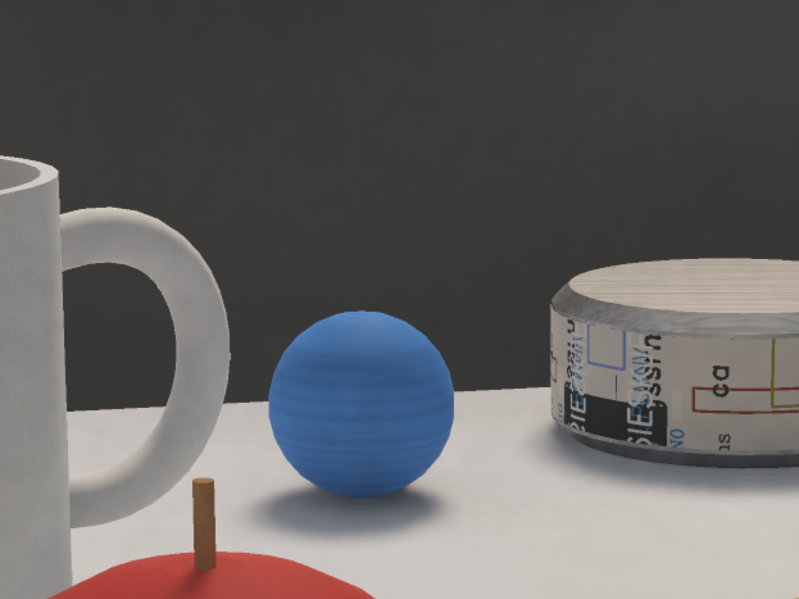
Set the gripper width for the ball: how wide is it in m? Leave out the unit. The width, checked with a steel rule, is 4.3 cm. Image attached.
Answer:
0.043
